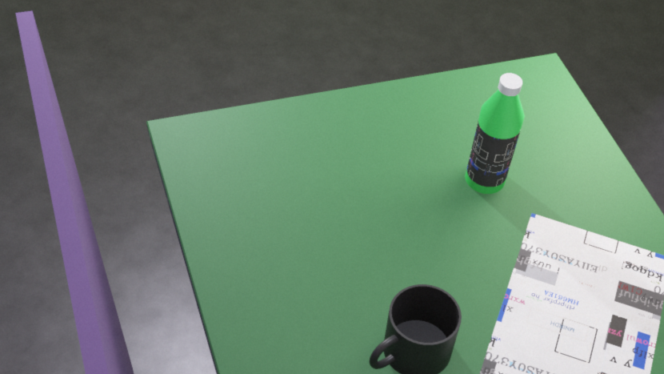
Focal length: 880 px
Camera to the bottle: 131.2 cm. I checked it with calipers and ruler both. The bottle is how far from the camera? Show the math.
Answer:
Distance from the camera = 131.2 cm (your figure)
No estimate is needed, so the answer is 131.2 cm.
